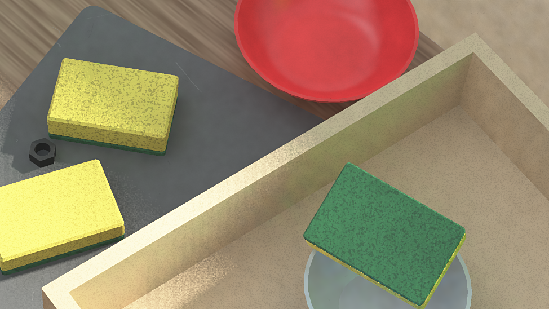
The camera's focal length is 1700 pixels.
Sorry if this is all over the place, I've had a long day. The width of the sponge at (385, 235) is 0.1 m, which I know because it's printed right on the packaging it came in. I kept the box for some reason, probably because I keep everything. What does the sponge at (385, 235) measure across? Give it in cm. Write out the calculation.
True size = 10.0 cm (as stated)
Answer: 10.0 cm
